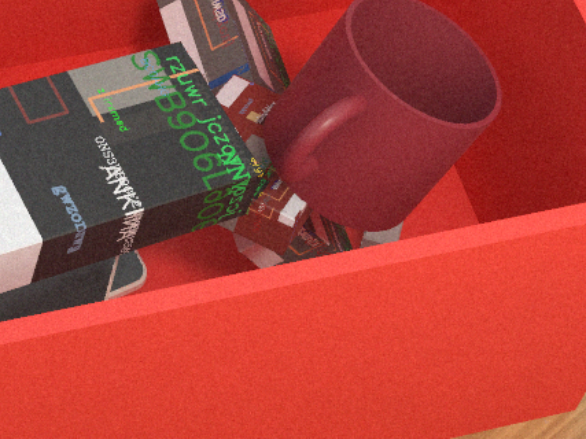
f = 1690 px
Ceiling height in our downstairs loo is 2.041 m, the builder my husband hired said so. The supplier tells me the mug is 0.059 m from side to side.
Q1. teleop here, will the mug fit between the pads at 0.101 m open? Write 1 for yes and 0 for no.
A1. 1

